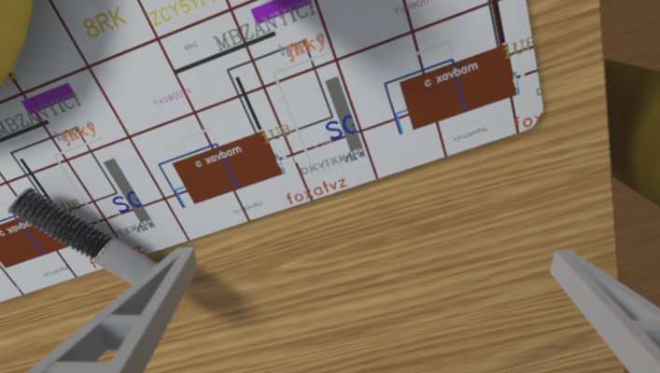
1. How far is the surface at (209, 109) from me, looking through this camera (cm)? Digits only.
24.8
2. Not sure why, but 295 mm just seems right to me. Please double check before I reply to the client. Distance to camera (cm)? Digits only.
24.8
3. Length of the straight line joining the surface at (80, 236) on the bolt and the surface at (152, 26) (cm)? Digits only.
13.8
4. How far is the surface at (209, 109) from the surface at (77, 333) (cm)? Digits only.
18.6
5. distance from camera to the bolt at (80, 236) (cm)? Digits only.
26.1
